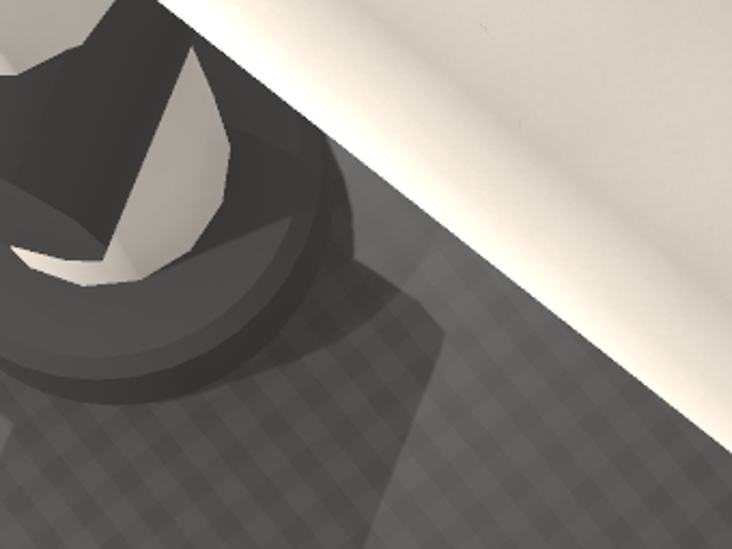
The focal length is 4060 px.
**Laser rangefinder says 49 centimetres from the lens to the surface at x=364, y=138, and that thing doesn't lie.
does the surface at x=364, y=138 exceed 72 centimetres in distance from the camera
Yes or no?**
No.

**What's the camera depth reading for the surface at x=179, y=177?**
The depth is 82.2 centimetres.

